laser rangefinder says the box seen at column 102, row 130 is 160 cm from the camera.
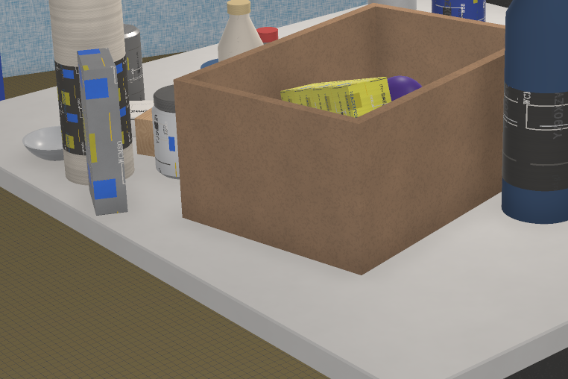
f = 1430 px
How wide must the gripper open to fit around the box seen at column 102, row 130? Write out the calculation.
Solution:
Distance from the camera = 160.0 cm (given)
Opposite edges: (84, 133), (121, 129)
Apparent span = √((121 − 84)² + (133 − 129)²) = 37 px
Physical span = distance from the camera × apparent span ÷ focal length = 160.0 × 37 ÷ 1430 = 4.1 cm
